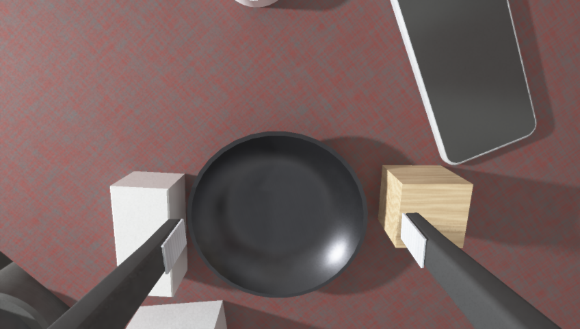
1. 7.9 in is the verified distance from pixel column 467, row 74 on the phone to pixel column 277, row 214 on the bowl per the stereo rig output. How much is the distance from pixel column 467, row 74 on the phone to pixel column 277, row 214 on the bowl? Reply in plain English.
Straight line: 7.9 in.
